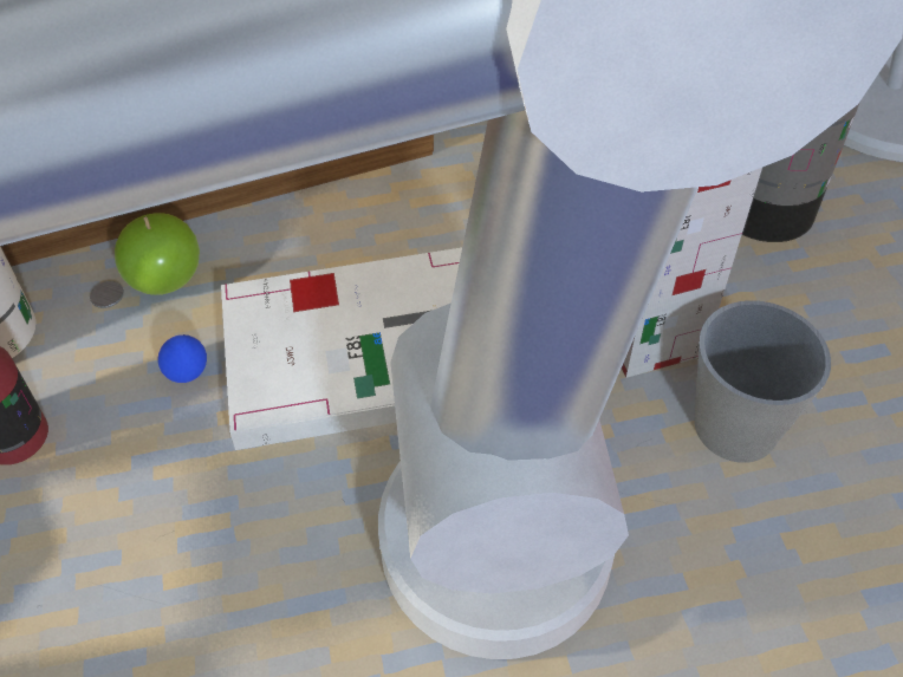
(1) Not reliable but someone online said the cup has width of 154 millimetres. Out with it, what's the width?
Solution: ~70 millimetres
